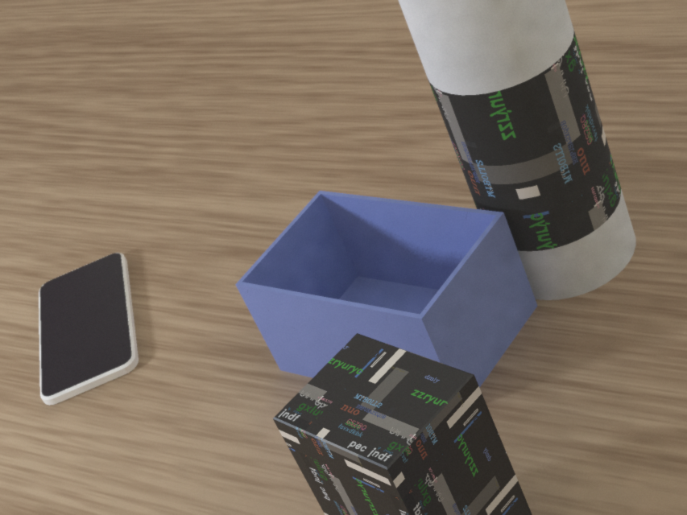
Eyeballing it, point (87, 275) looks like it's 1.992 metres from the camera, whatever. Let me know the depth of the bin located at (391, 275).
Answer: 0.915 metres
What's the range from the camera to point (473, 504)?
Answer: 0.652 metres
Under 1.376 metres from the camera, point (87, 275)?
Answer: yep
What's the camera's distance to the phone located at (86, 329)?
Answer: 0.997 metres
